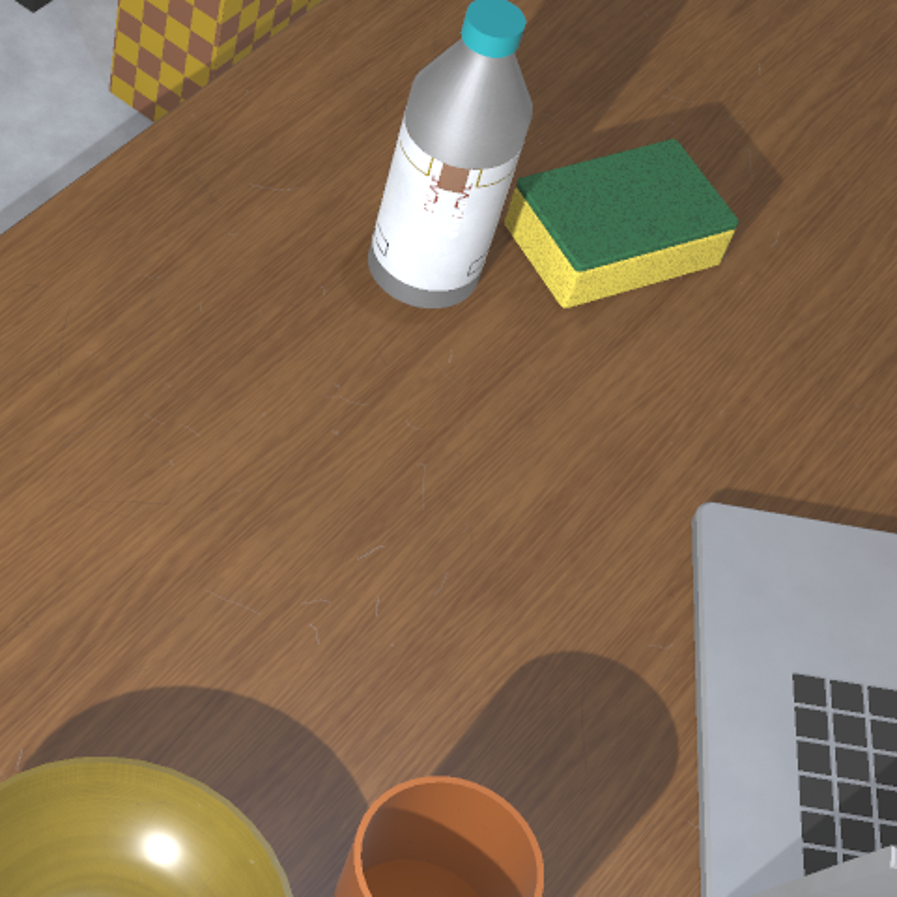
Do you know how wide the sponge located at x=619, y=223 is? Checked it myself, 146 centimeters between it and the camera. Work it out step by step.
Distance from the camera = 146.0 cm (your figure)
Edge pixels: (603, 158), (639, 286)
Apparent size = √((639 - 603)² + (286 - 158)²) = 133 px
Focal length ≈ 2040 px
Actual size = distance from the camera · apparent size / focal length = 146.0 · 133 / 2040 = 9.5 cm
